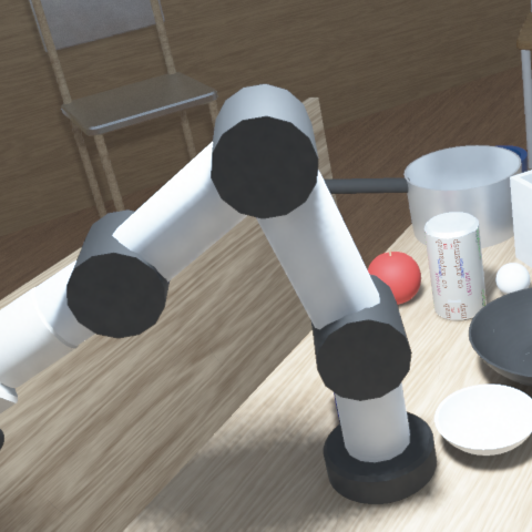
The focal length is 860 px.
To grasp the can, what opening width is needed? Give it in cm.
Around 6.5 centimeters.
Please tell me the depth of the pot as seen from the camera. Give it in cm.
Around 135.2 centimeters.
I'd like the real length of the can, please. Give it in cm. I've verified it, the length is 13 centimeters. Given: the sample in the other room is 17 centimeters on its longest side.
13 centimeters.
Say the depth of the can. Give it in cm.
Around 102.3 centimeters.
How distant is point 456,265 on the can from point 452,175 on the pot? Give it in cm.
Around 35.2 centimeters.
